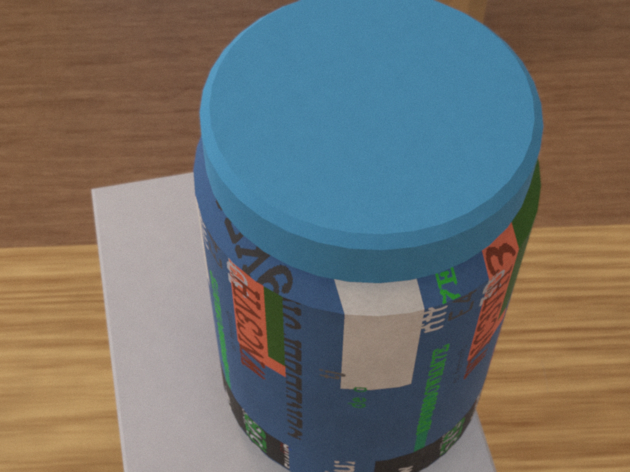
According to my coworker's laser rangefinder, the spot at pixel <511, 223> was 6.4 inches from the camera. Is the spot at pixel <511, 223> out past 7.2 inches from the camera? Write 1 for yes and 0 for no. 0
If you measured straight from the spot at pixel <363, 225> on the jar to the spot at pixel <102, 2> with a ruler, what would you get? It comes to 55.1 inches.
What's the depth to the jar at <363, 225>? The camera is 5.7 inches from the jar at <363, 225>.
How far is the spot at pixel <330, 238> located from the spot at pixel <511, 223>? Straight line: 1.3 inches.
